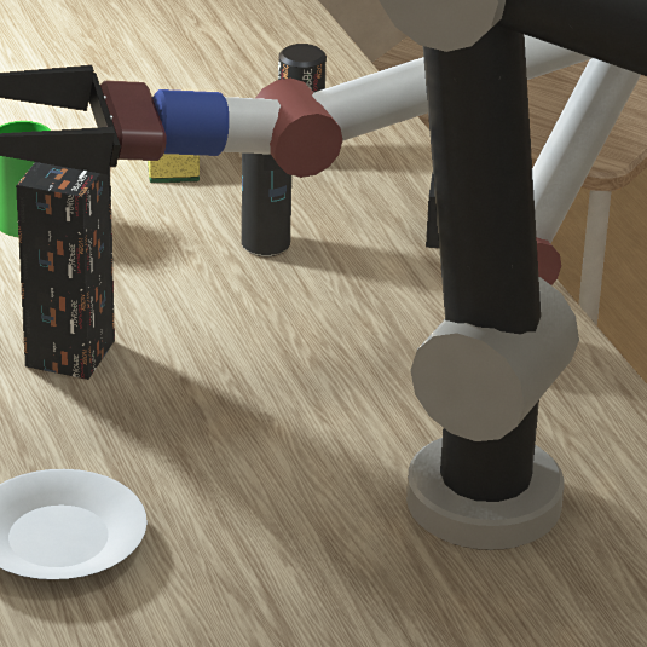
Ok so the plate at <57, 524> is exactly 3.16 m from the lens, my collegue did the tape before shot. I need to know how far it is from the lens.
3.16 m
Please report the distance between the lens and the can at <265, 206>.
about 3.65 m
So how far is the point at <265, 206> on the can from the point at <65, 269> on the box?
about 0.42 m
